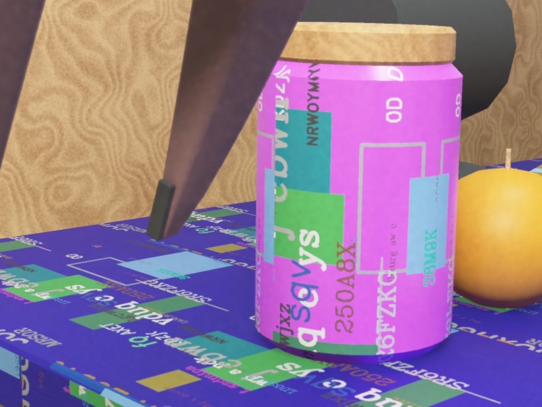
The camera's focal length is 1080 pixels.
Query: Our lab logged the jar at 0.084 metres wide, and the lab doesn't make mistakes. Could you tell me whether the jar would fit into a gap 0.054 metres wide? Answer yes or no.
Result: No
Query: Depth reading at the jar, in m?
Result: The jar has a depth from the camera of 0.428 metres.
